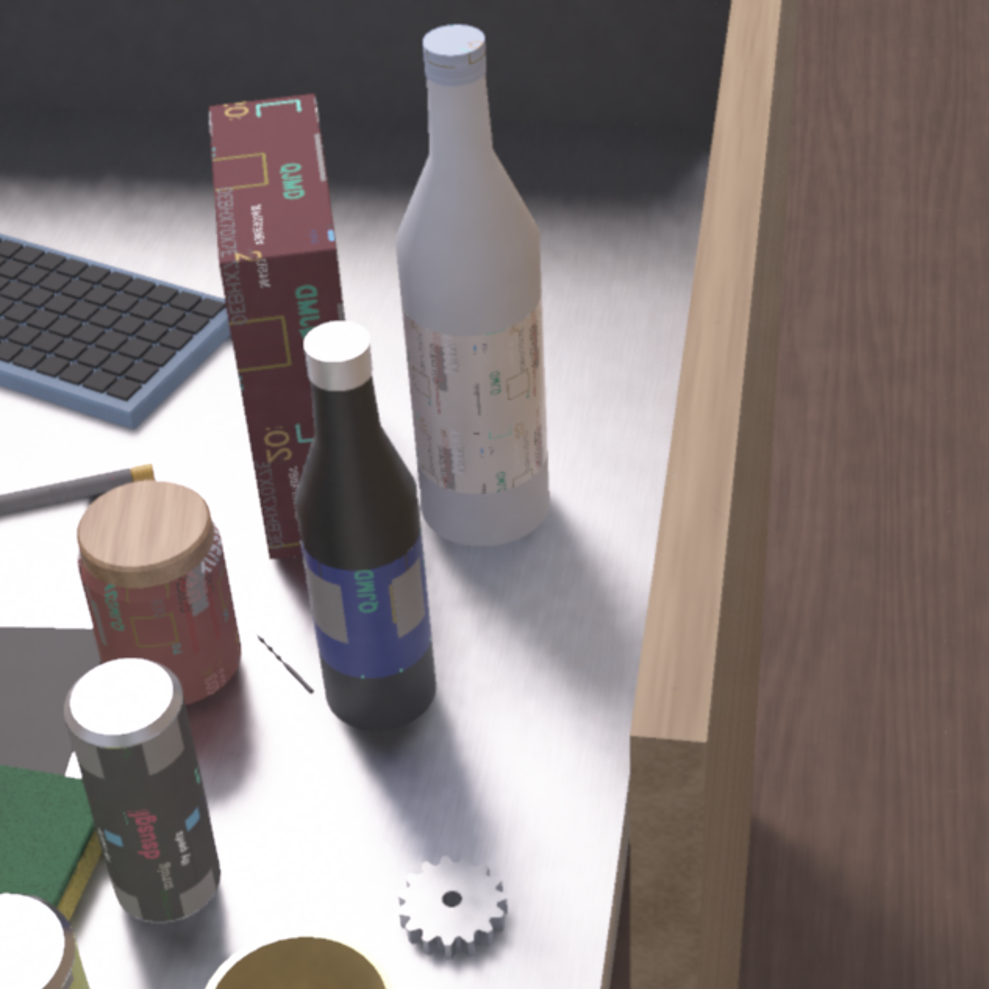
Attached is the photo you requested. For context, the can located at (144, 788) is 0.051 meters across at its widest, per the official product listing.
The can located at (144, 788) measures 0.051 meters across.
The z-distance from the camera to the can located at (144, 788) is 0.874 meters.
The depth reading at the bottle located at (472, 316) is 1.018 meters.
